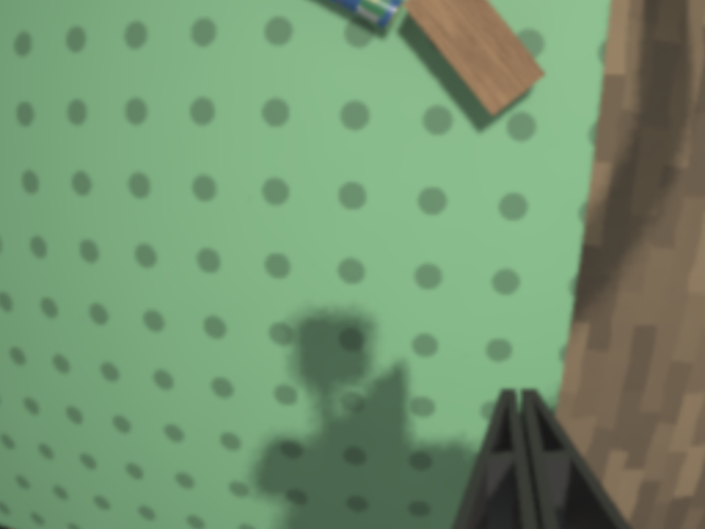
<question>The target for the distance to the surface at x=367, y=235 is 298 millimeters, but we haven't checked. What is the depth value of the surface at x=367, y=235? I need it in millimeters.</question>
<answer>395 millimeters</answer>
